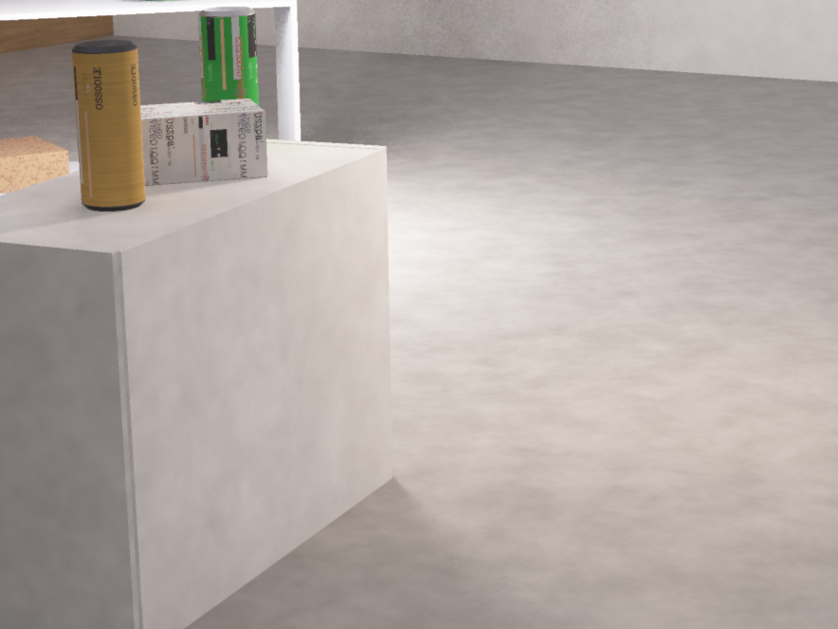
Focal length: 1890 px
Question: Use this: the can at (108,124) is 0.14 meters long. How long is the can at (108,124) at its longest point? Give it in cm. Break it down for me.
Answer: Physical size ≈ 14.0 cm (as stated)
Answer: 14.0 cm
